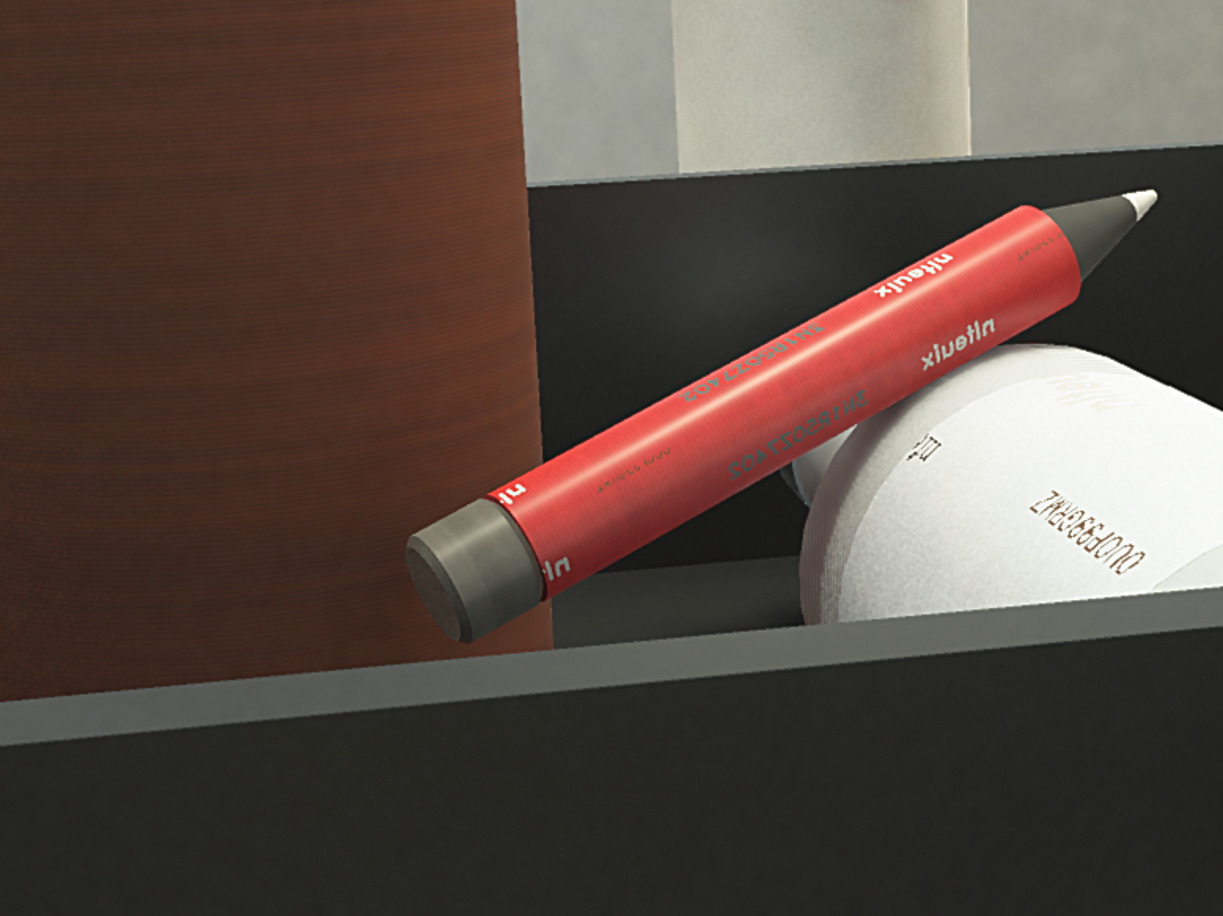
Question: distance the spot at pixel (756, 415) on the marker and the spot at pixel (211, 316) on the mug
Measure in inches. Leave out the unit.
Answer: 2.6

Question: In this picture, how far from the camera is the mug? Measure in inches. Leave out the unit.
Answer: 11.1

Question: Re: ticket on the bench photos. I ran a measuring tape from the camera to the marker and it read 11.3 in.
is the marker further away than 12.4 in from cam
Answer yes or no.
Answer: No

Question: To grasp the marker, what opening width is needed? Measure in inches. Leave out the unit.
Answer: 0.5

